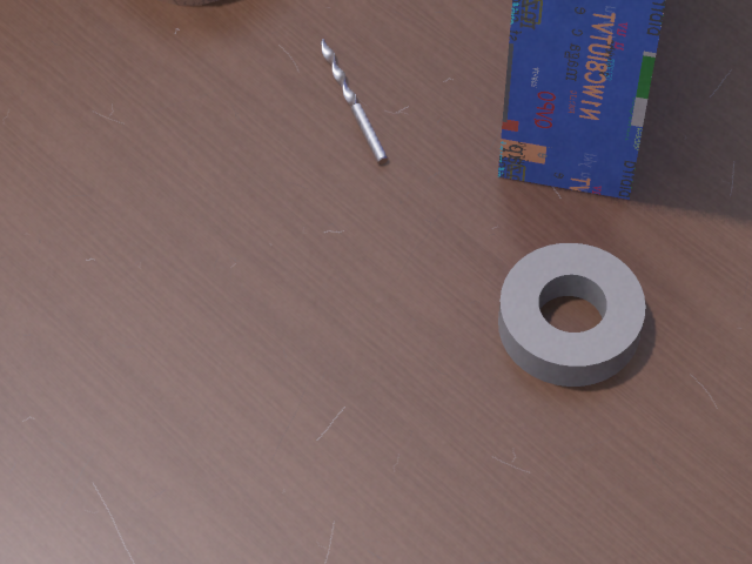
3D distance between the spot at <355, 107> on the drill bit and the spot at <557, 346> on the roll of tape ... 0.176 m.
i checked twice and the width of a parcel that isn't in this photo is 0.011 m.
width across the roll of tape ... 0.068 m.
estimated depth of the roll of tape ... 0.919 m.
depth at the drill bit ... 1.01 m.
